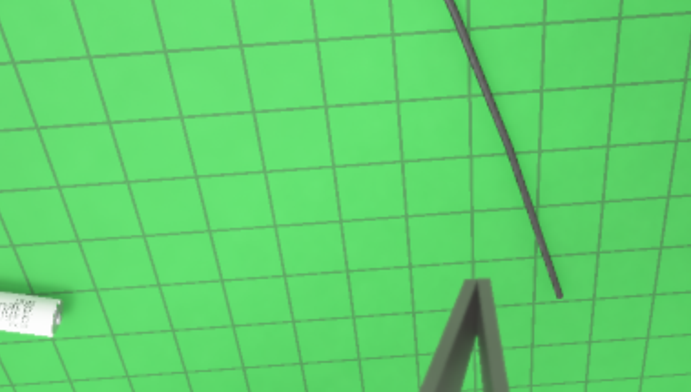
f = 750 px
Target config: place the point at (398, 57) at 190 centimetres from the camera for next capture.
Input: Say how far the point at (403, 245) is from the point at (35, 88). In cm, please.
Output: about 14.5 centimetres
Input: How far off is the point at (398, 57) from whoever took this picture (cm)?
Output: about 25.1 centimetres
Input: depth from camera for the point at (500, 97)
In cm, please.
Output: about 25.9 centimetres
